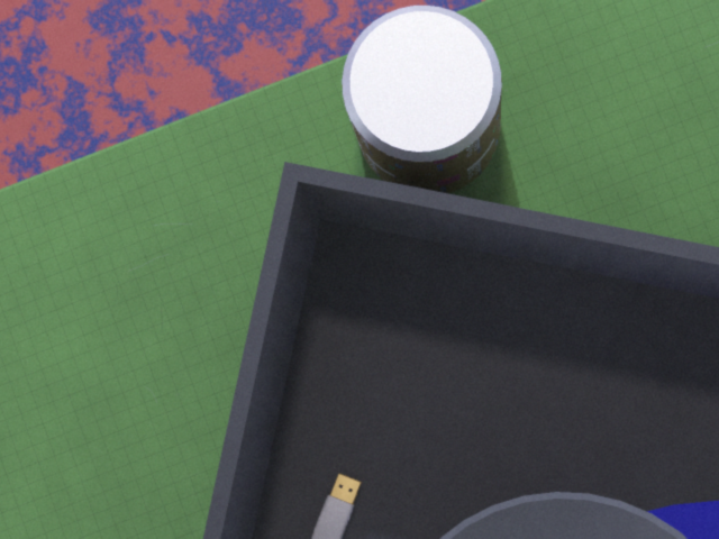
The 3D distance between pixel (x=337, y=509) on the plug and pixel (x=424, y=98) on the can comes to 0.218 m.
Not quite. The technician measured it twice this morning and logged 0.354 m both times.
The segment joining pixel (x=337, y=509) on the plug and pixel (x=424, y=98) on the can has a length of 0.354 m.
